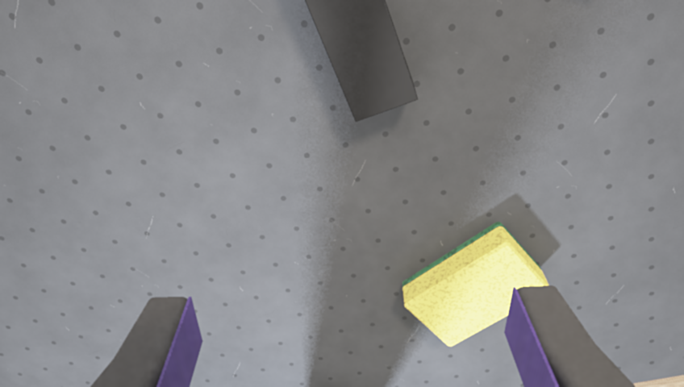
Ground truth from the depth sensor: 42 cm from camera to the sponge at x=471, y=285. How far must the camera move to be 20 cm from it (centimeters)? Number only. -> 22
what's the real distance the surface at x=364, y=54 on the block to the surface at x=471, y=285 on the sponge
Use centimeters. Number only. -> 21.2
